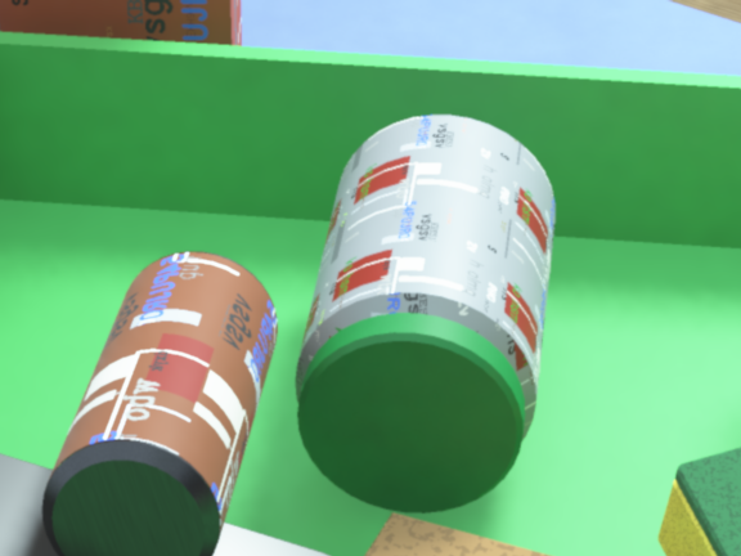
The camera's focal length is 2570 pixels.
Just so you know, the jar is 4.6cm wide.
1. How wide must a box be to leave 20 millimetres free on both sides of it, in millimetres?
86 millimetres
